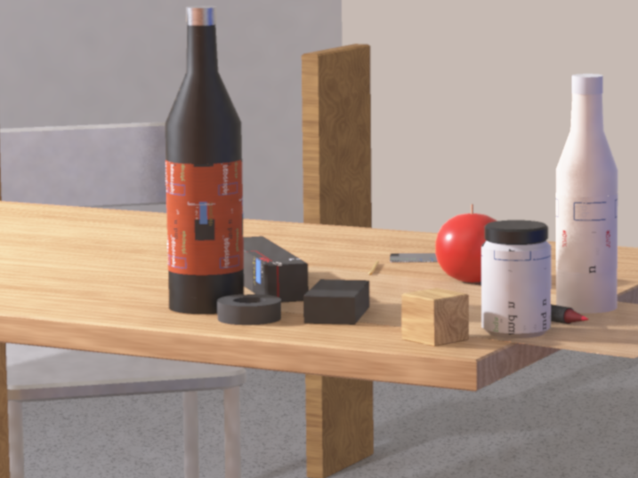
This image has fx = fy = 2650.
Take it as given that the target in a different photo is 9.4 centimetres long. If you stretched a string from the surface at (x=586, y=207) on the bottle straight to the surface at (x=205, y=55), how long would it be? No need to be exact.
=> 40 centimetres
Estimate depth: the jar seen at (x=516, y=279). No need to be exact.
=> 246 centimetres
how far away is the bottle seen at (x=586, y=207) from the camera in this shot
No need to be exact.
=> 258 centimetres
